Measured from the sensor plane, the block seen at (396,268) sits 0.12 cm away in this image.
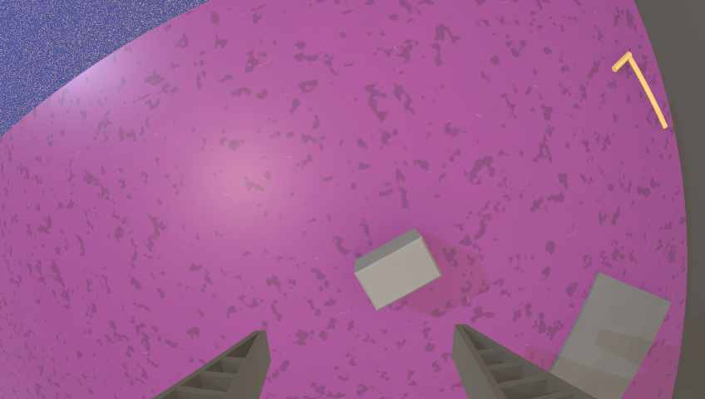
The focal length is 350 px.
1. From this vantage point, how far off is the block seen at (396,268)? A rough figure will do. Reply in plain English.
About 17 cm, going by the photo. Is 0.12 cm a typo?
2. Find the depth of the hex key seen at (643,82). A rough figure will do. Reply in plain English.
18 cm, roughly.
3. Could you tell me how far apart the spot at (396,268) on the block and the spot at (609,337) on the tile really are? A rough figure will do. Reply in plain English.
The distance is about 19 cm.
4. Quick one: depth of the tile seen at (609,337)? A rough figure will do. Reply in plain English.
The depth is 20 cm.
